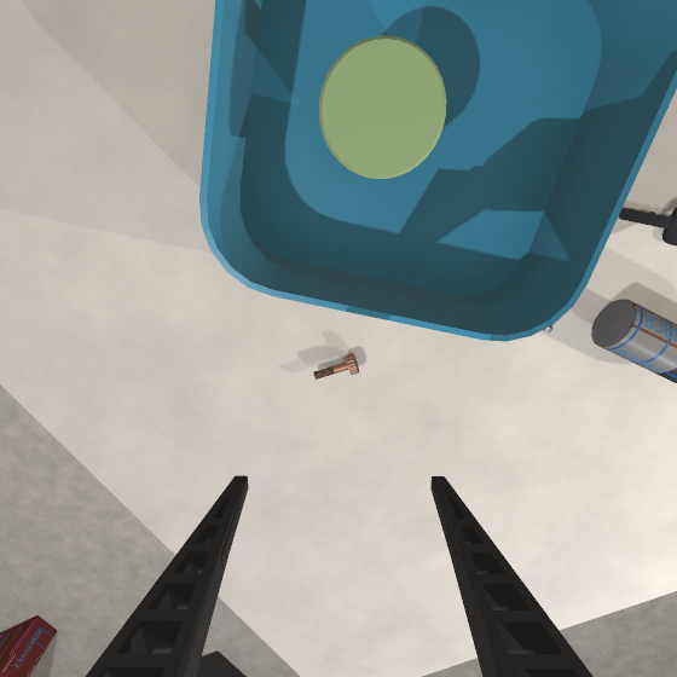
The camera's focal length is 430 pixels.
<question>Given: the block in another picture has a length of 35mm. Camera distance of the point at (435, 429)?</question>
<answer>324mm</answer>
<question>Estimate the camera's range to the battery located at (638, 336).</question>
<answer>256mm</answer>
